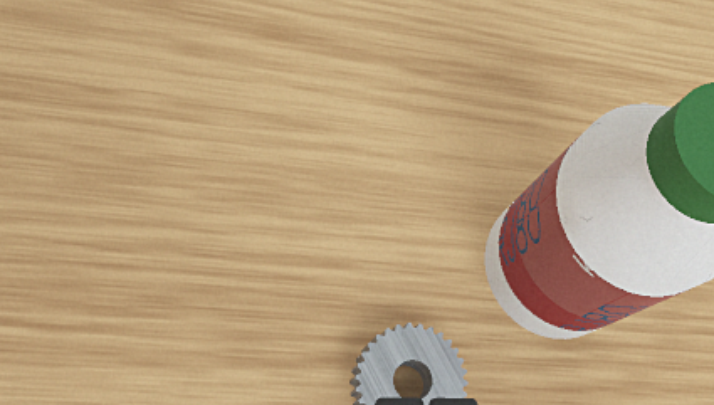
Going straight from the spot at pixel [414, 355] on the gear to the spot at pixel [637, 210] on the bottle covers 8.7 cm.
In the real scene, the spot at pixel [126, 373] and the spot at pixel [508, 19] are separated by 18 cm, point to point.
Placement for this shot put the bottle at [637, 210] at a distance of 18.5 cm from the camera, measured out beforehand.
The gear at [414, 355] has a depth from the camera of 24.2 cm.
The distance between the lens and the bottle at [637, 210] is 18.5 cm.
